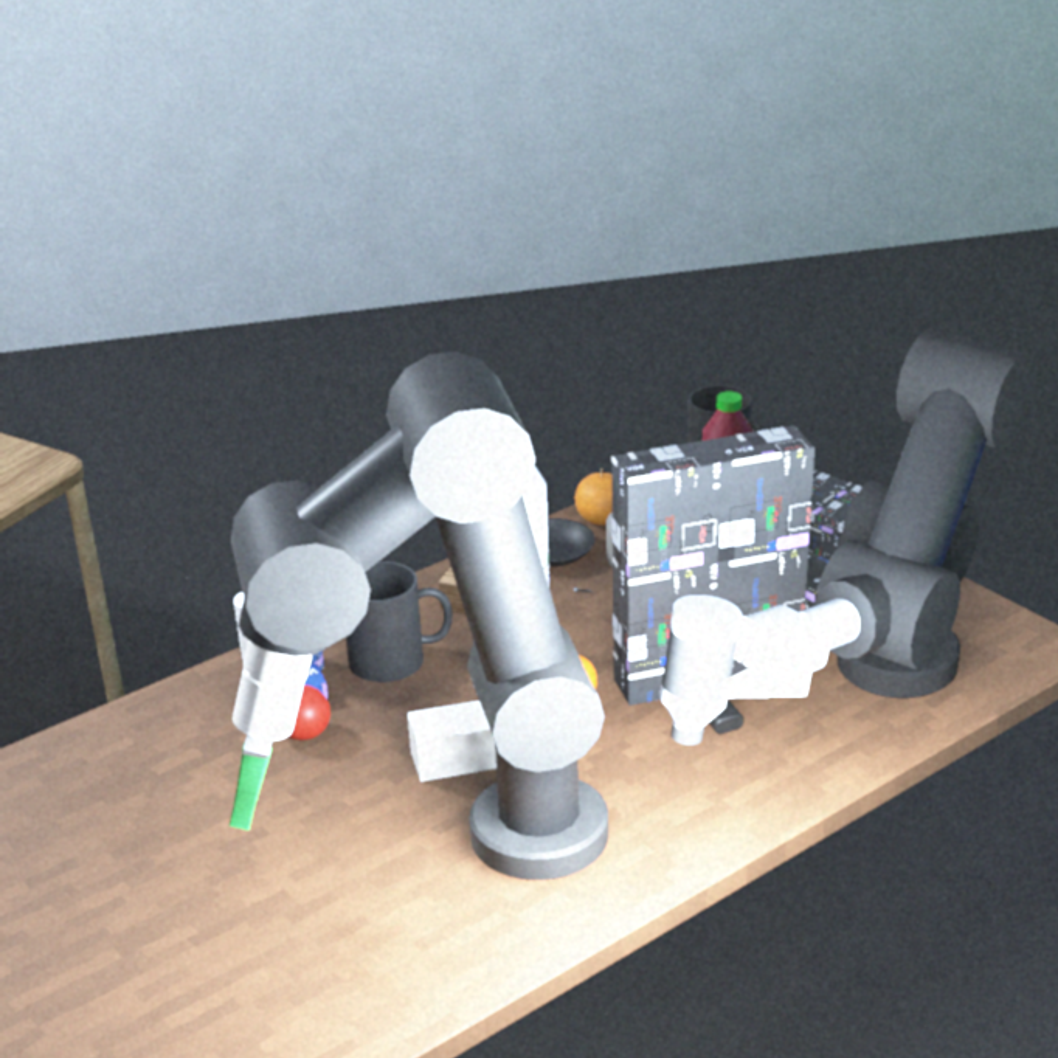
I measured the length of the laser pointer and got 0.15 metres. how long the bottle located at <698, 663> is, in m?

0.14 metres

